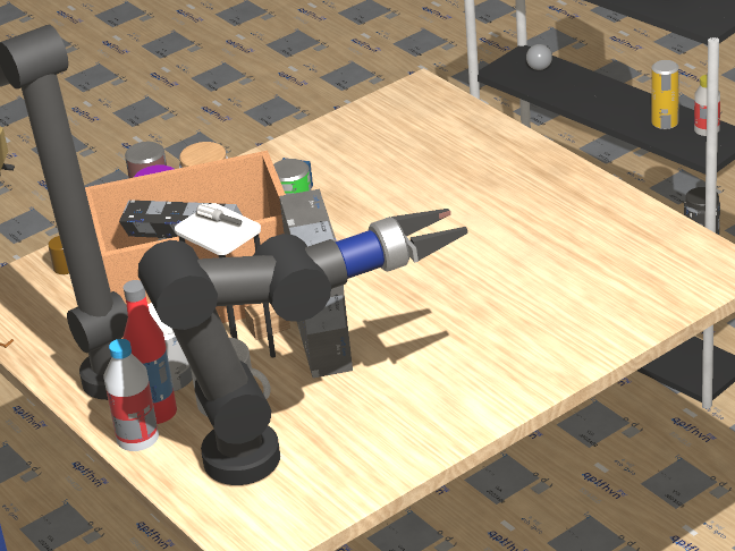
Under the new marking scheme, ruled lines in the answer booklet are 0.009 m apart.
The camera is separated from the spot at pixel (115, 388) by 2.91 m.
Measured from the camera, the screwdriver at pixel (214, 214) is 2.99 m away.
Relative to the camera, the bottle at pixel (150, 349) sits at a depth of 2.94 m.
